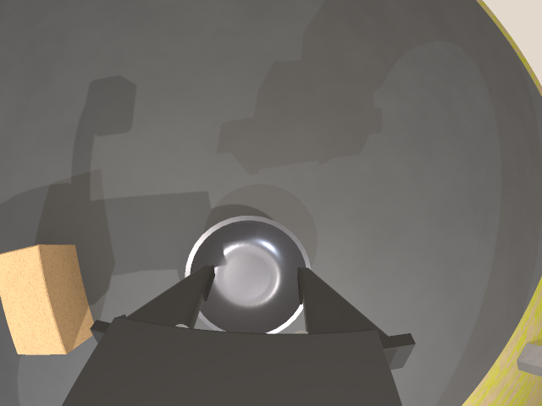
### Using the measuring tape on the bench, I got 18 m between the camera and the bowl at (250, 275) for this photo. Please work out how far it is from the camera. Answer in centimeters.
Roughly 17.5 cm. The 18 m figure must have the wrong number or unit.

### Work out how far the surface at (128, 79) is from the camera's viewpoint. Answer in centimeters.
Roughly 18.2 cm from the viewpoint.

